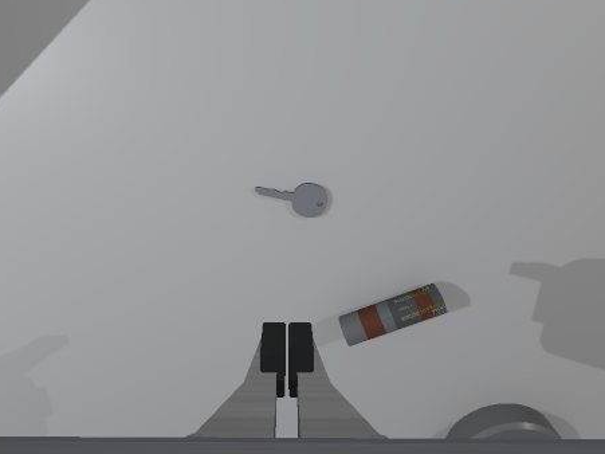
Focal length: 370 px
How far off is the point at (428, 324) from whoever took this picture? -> 28.5 cm
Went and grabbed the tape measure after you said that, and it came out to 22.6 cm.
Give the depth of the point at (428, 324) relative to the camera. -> 22.6 cm
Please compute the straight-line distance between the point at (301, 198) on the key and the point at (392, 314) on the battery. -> 7.9 cm
